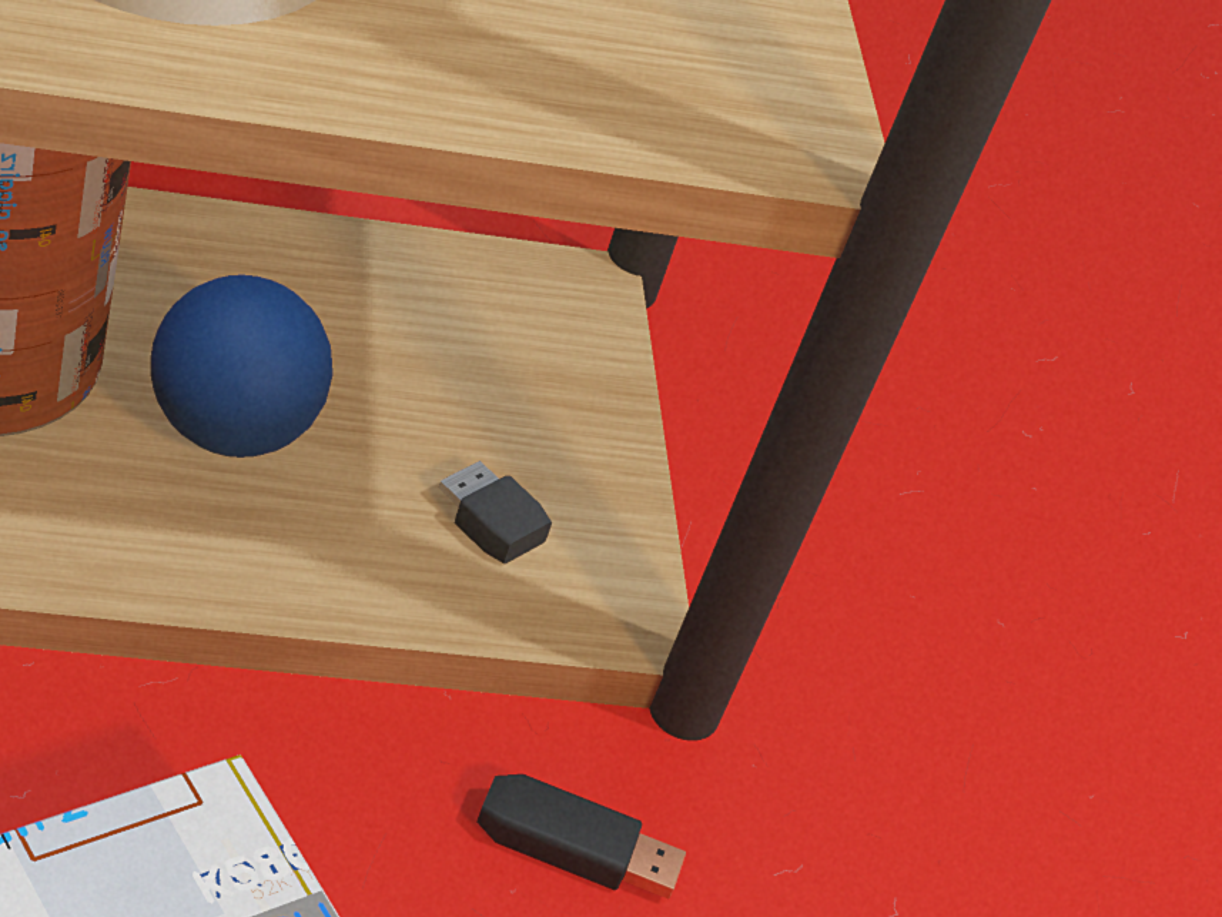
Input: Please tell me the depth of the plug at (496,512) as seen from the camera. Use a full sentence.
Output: Measured from the camera, the plug at (496,512) is 24.3 inches away.
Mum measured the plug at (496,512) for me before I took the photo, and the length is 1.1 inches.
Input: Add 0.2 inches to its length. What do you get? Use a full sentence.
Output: That comes to 1.3 inches.
